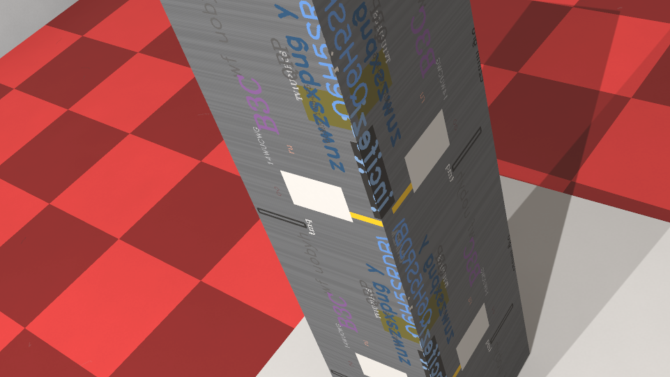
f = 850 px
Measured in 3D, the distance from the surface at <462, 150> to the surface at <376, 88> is 0.045 metres.
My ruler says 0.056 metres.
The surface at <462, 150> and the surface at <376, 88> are 0.056 metres apart.
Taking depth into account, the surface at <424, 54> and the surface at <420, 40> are 0.005 metres apart.
